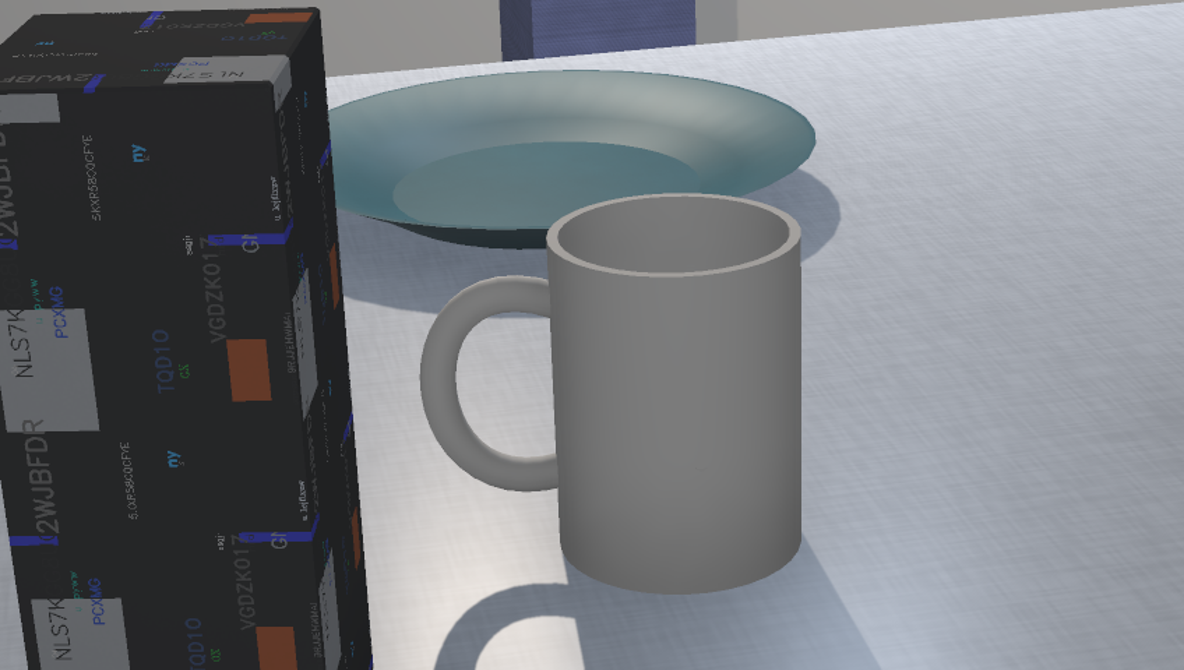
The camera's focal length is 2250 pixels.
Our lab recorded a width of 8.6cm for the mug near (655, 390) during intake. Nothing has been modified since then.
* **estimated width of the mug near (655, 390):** 8.6cm
